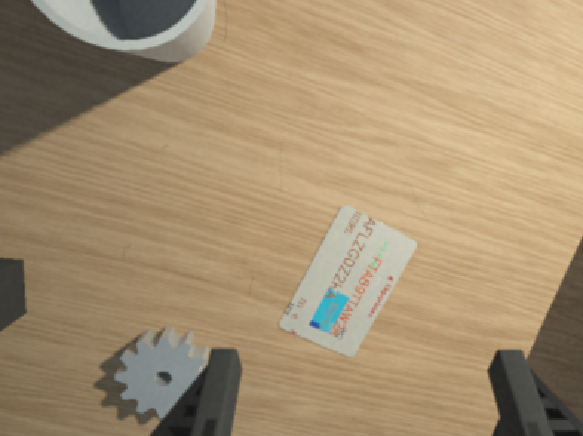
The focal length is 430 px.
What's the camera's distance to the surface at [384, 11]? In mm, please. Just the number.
238

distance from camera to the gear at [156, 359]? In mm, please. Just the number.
243

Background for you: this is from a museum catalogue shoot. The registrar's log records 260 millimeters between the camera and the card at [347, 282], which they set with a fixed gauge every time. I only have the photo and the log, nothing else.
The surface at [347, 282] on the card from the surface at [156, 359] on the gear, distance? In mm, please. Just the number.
121

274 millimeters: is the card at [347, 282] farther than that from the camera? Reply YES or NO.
NO

